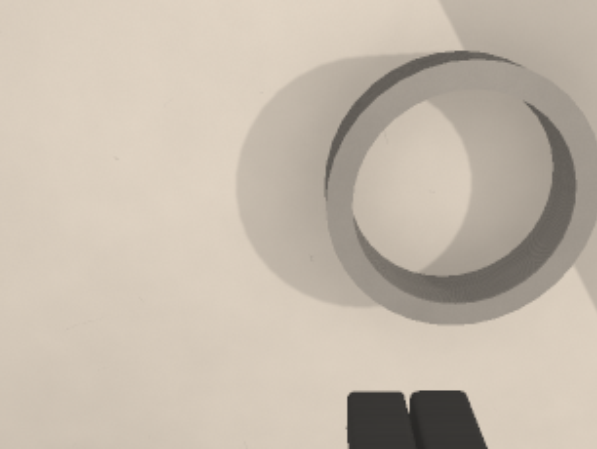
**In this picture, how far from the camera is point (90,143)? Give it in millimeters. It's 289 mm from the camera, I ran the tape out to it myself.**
289 mm

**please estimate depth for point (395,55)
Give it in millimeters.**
273 mm

